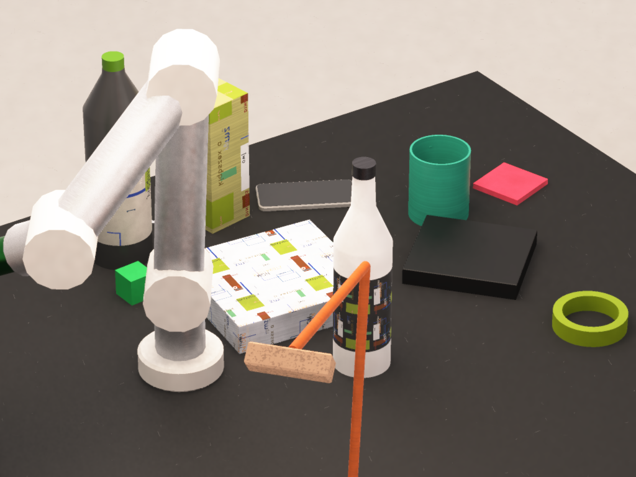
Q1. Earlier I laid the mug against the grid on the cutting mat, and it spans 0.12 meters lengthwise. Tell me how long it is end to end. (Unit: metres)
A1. 0.12 meters.

